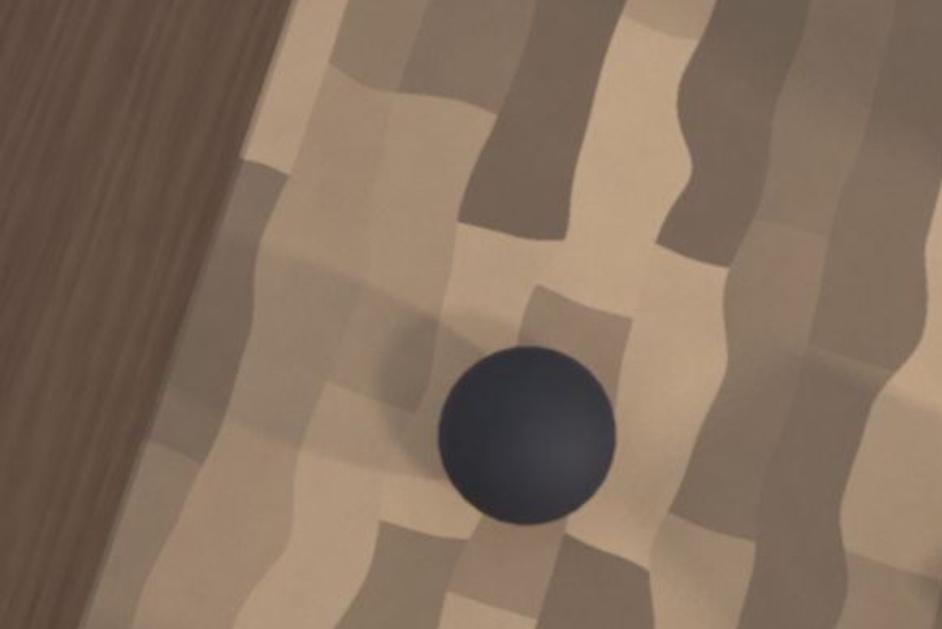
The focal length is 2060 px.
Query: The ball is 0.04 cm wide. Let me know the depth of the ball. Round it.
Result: ~0.44 m.
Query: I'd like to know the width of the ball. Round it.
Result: That 0.04 cm doesn't fit this picture. I'd estimate 0.04 m.
